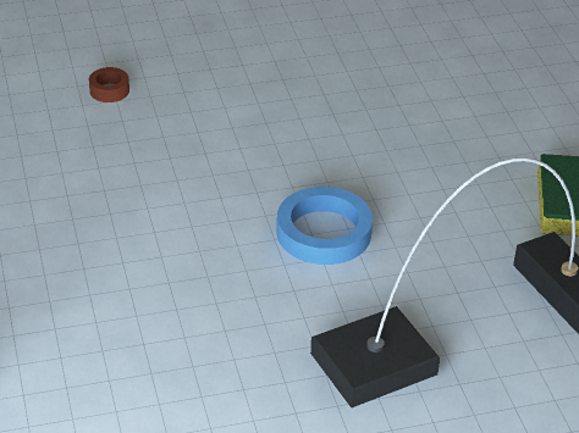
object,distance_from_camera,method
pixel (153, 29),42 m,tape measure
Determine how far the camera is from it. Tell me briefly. Roughly 1.92 m. The 42 m figure must have the wrong number or unit.
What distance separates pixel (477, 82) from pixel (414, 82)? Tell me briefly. roughly 0.08 m
